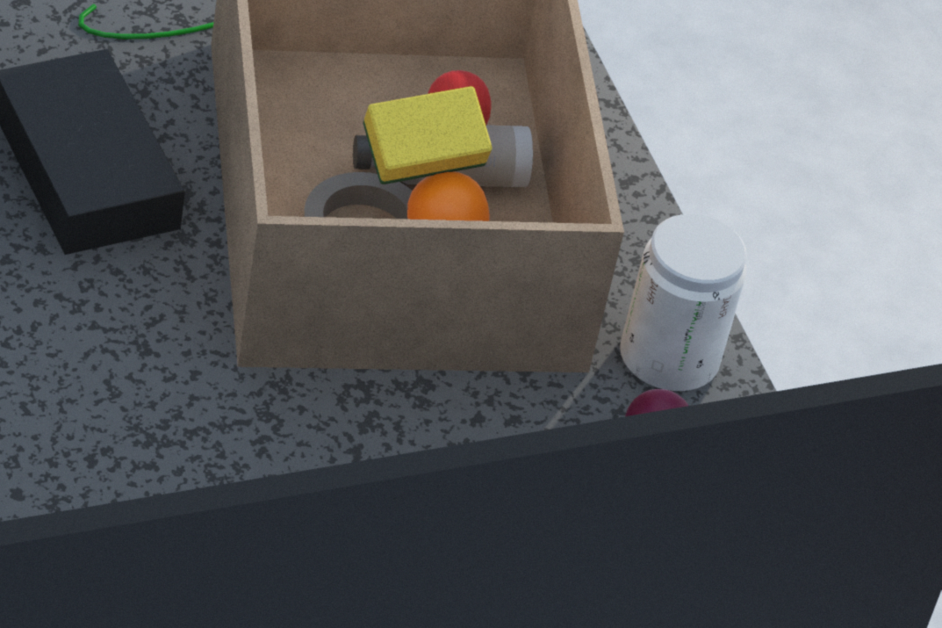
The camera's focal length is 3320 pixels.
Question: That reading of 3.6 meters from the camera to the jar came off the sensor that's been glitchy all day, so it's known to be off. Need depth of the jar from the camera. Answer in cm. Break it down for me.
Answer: Real span ≈ 8.5 cm
Endpoints: (635, 288), (733, 316)
Apparent span = sqrt((733 - 635)^2 + (316 - 288)^2) = 102 px
Distance = focal length * real span / apparent span = 3320 * 8.5 / 102 = 276.7 cm
